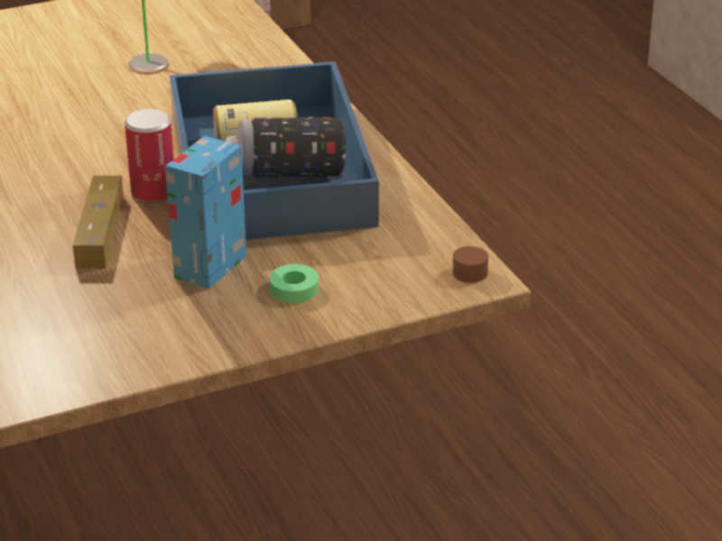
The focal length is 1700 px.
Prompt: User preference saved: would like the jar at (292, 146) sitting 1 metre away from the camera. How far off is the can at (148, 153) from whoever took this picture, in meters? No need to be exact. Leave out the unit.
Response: 2.4

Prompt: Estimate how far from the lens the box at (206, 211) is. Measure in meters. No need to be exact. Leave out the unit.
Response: 2.2

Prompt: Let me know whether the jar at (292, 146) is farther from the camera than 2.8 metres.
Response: No.

